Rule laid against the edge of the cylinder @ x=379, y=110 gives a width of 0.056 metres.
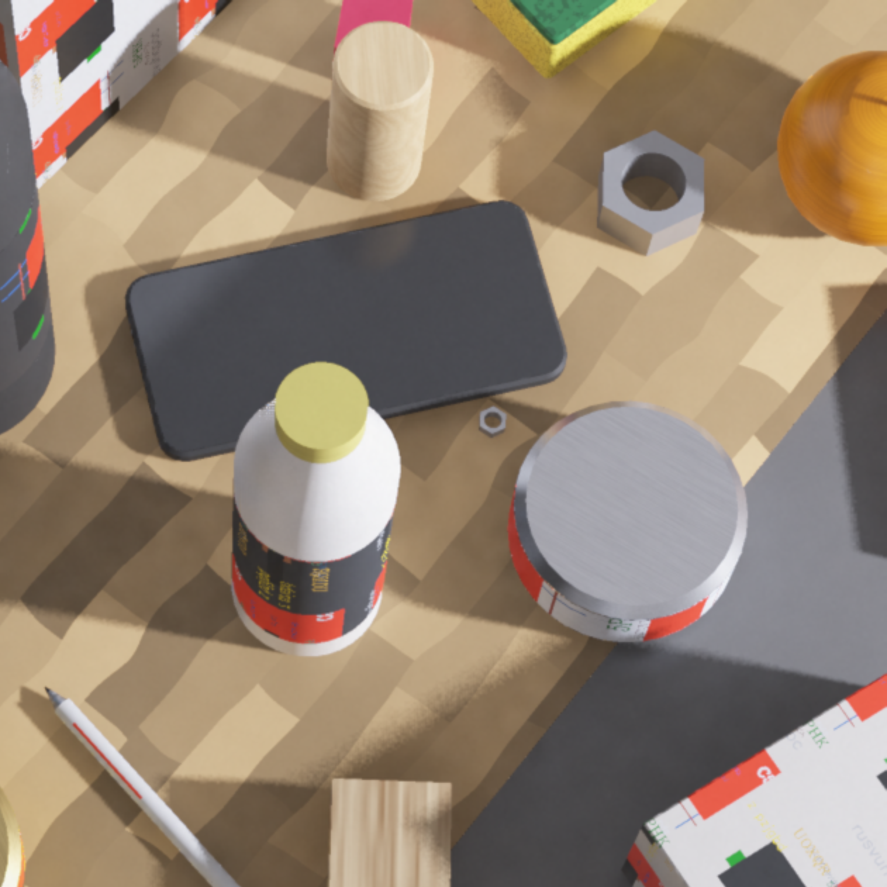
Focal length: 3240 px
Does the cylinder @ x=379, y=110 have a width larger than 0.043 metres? yes
